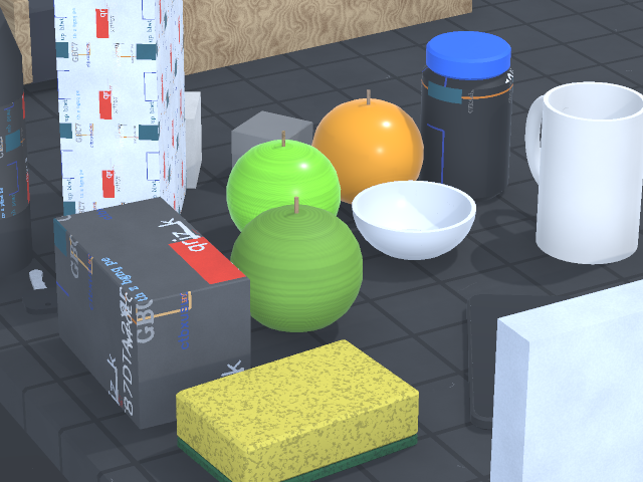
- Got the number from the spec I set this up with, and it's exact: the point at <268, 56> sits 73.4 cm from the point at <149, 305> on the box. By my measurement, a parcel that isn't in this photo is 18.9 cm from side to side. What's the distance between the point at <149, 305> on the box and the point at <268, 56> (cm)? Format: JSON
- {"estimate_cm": 73.4}
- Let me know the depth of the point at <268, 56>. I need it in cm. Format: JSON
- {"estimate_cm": 223.3}
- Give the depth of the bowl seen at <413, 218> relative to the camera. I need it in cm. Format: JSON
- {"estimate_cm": 187}
